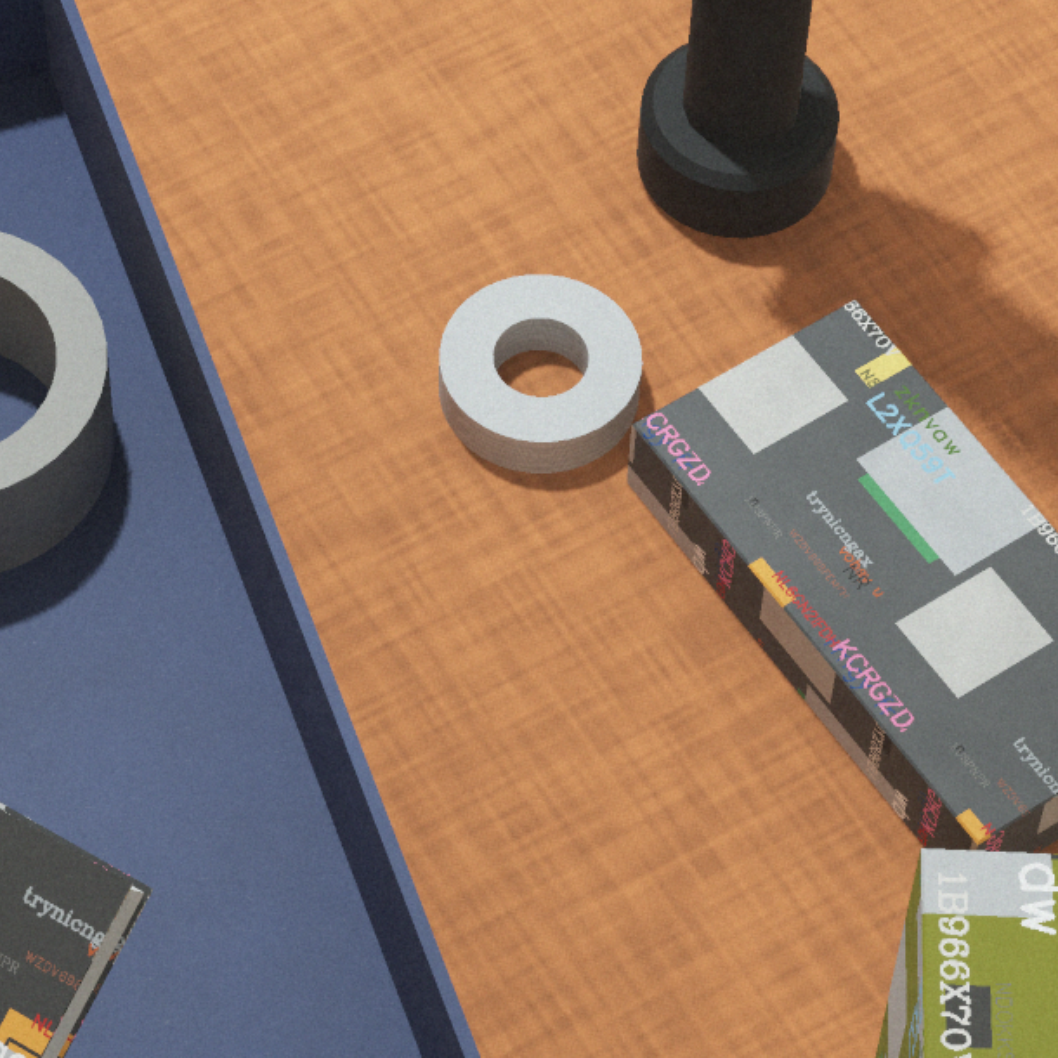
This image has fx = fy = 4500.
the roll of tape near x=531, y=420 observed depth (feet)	4.9
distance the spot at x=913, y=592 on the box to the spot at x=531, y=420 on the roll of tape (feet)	0.5
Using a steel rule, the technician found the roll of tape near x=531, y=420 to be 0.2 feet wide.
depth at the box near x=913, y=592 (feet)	4.3
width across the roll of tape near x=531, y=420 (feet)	0.2
